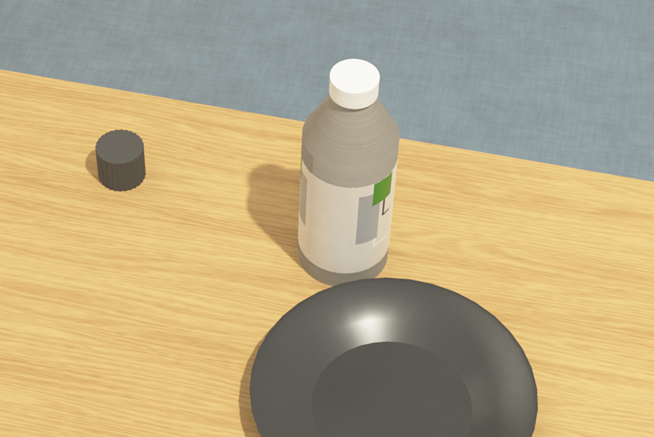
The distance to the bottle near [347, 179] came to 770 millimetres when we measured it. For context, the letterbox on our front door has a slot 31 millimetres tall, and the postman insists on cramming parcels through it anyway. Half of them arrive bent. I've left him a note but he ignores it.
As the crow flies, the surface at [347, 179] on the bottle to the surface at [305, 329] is 83 millimetres.
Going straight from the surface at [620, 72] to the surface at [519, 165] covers 1073 millimetres.
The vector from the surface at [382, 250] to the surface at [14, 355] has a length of 197 millimetres.
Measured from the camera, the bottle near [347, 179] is 770 millimetres away.
